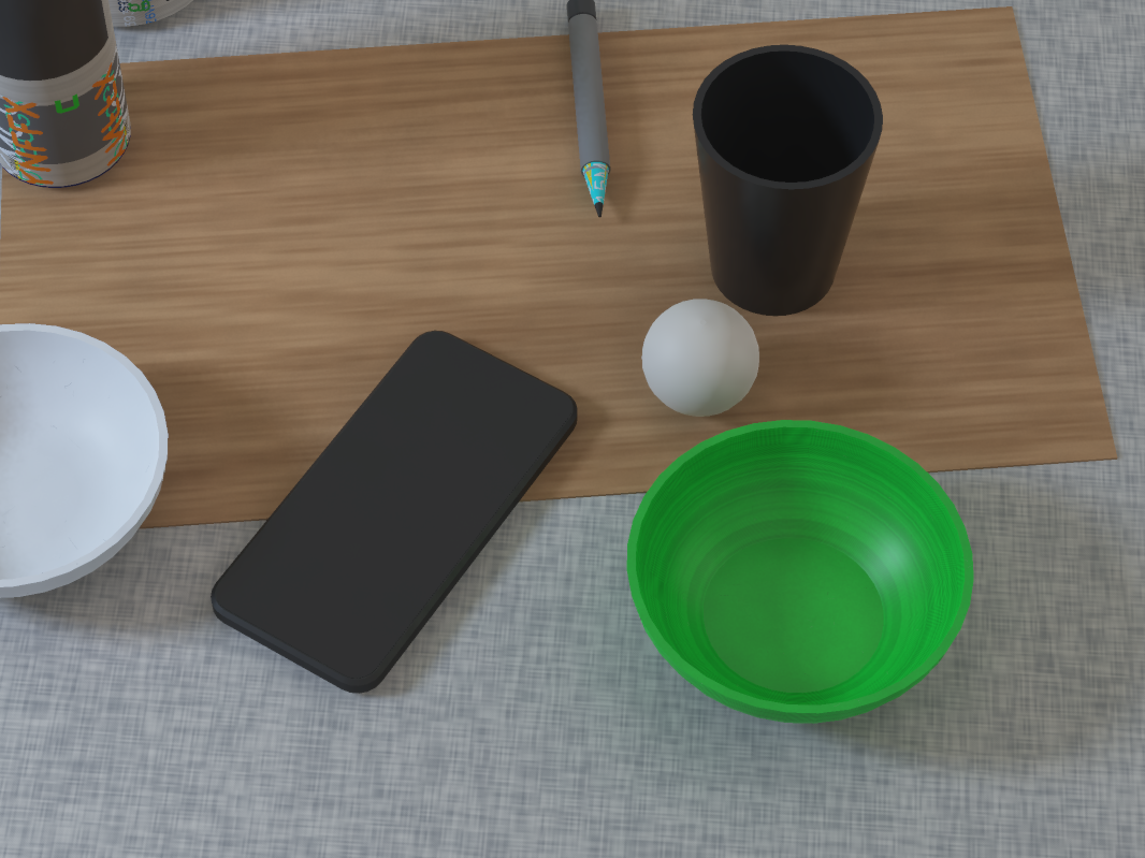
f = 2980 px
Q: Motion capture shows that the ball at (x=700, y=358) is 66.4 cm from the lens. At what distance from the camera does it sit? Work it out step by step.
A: Depth = 66.4 cm (your figure)
There's nothing to calculate: the depth is 66.4 cm.
